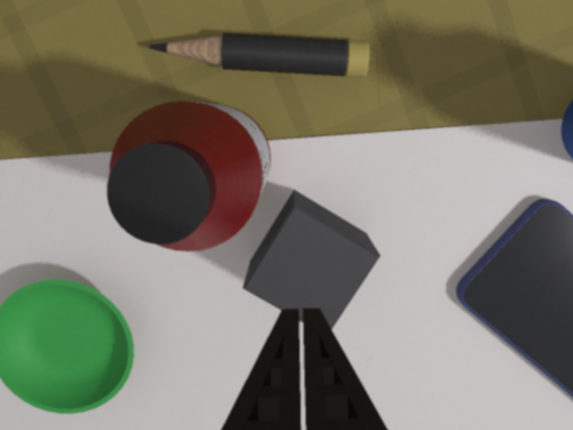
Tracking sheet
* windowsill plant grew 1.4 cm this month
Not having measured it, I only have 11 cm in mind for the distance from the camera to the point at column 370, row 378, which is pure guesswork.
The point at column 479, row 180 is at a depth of 26.7 cm.
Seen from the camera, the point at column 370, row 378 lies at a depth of 29.1 cm.
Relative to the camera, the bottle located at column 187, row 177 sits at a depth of 14.5 cm.
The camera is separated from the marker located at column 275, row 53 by 24 cm.
